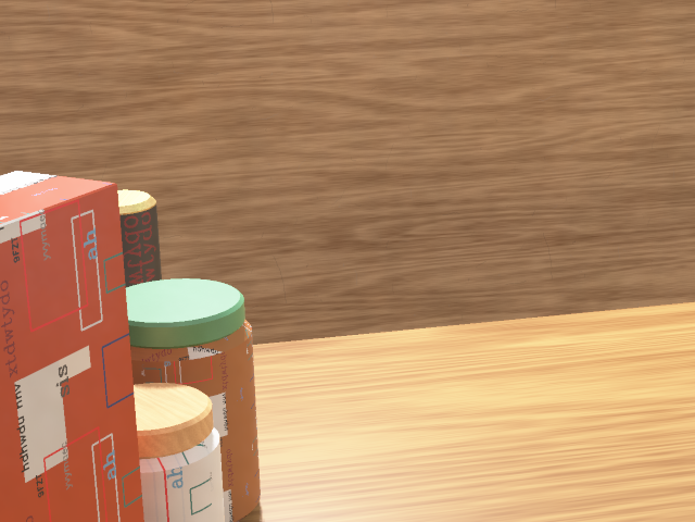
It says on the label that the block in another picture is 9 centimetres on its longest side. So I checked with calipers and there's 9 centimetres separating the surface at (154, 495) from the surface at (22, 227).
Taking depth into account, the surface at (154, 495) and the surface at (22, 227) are 9 centimetres apart.
